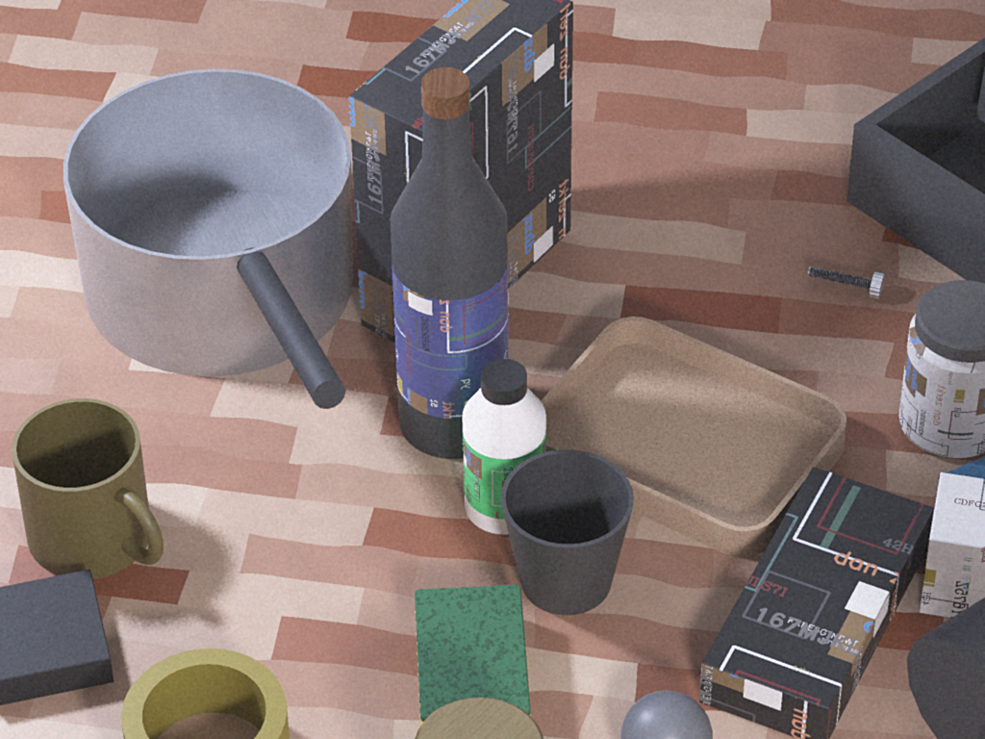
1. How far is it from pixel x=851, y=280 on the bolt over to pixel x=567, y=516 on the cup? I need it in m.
0.32 m
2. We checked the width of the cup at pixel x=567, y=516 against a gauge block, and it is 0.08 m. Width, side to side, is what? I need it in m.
0.08 m
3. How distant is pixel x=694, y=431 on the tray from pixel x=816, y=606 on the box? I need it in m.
0.21 m
